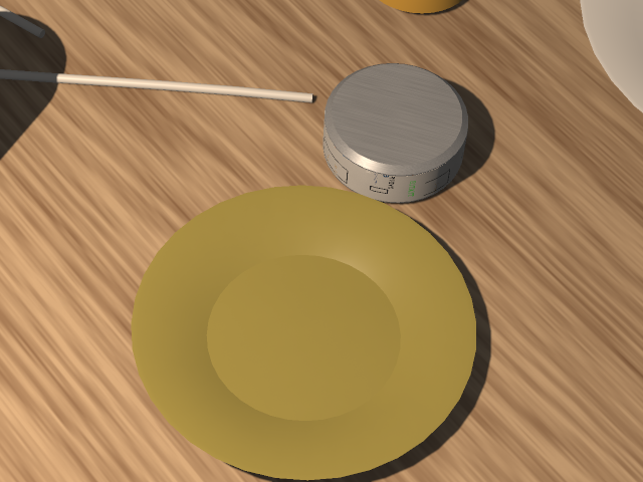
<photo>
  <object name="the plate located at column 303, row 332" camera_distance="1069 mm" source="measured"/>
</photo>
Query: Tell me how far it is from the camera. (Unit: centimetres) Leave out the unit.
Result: 106.9
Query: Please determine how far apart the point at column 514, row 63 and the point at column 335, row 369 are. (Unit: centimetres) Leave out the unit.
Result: 31
